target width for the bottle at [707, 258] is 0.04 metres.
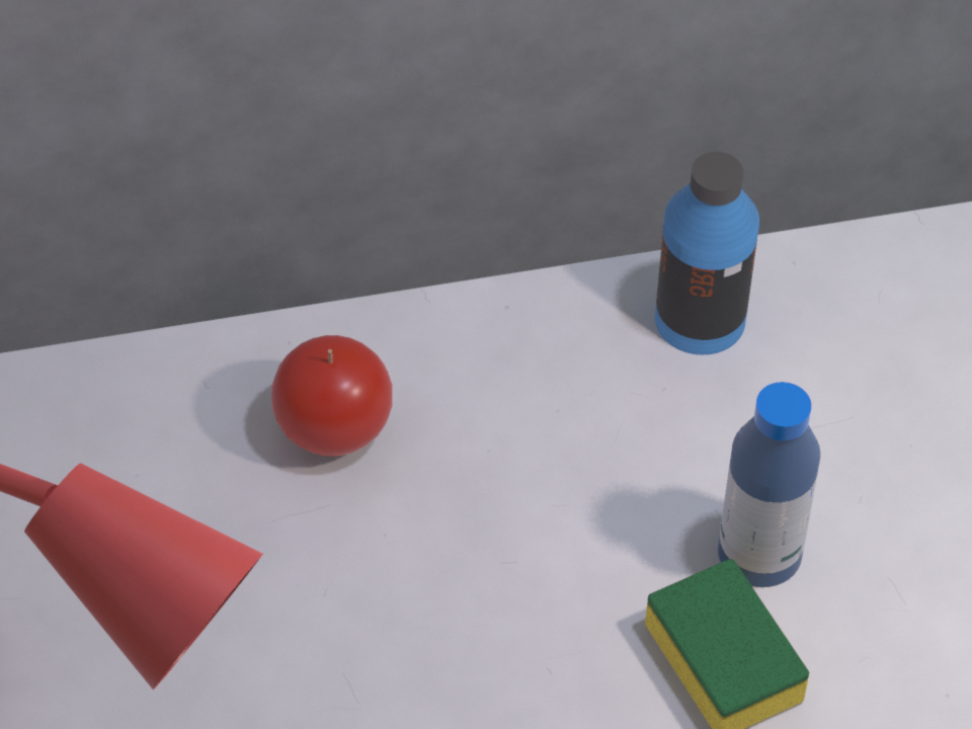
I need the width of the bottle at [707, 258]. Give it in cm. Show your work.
Distance ~ 171.0 cm
Opposite edges: (661, 248), (753, 258)
Apparent size = sqrt((753 - 661)**2 + (258 - 248)**2) = 93 px
Focal length ~ 2910 px
True size = distance * apparent size / focal length = 171.0 * 93 / 2910 = 5.5 cm
